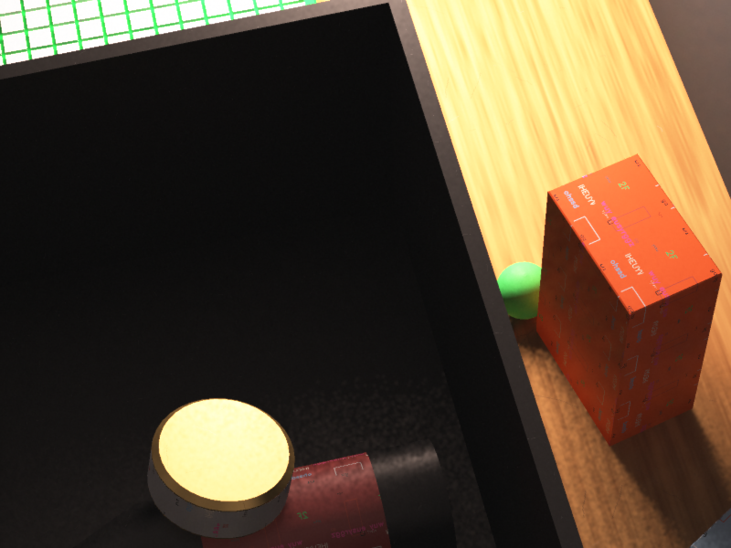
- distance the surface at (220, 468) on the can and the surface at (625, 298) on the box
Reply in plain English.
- About 0.257 m.
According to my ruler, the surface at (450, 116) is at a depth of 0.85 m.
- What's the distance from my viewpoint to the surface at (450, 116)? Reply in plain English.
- That's 0.85 m.
